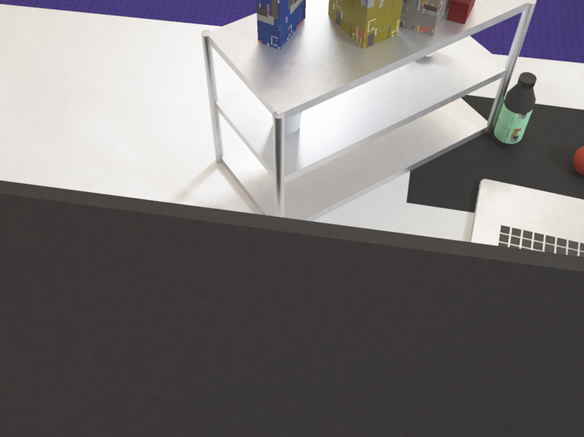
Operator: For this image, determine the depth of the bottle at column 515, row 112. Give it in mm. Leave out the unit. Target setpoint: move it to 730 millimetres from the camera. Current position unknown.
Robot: 1313
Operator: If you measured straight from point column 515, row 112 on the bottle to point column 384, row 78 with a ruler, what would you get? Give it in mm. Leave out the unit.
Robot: 251
